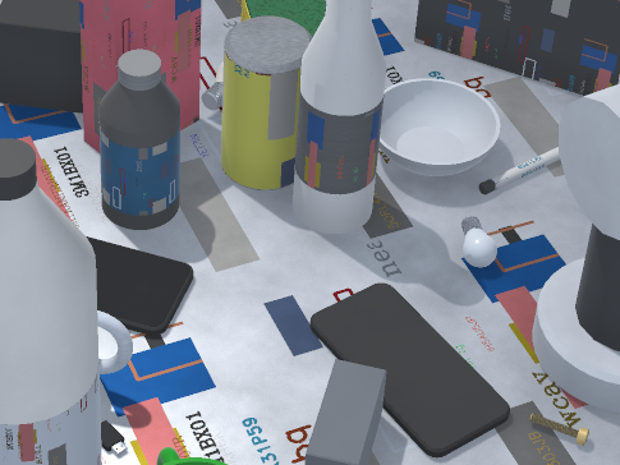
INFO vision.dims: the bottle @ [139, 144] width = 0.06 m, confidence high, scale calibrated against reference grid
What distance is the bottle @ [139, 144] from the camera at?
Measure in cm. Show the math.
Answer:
Actual size = 6.0 cm (your figure)
Opposite edges: (100, 139), (179, 139)
Size in the image = 179 - 100 = 79 px
Focal length ≈ 1830 px
Distance = focal length * actual size / size in the image = 1830 * 6.0 / 79 = 139.0 cm
